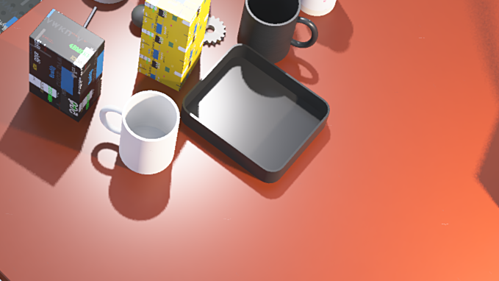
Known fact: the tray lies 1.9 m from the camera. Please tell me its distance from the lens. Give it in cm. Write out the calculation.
Distance from the camera ~ 190.0 cm, as given
Answer: 190.0 cm
